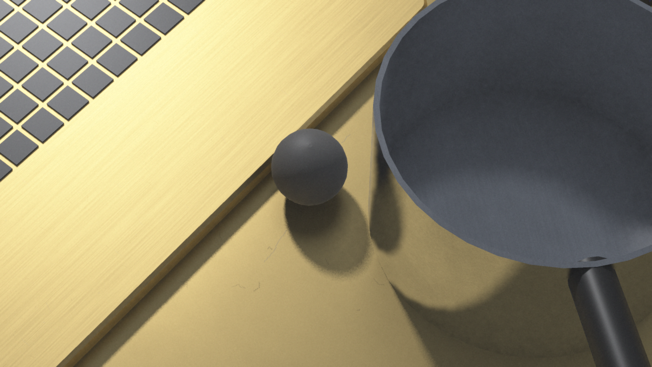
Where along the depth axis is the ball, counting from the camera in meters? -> about 0.762 m
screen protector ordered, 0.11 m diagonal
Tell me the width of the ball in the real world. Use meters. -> about 0.039 m
